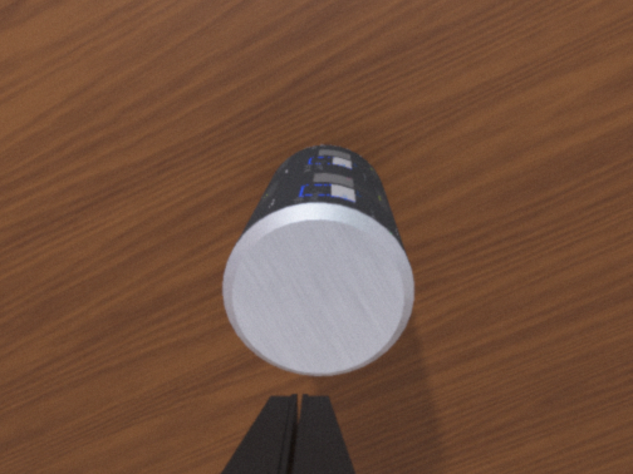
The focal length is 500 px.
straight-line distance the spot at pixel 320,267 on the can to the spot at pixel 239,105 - 5.4 in
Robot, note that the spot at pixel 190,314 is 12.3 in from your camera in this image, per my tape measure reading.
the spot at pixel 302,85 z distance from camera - 10.4 in
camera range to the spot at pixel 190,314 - 12.3 in
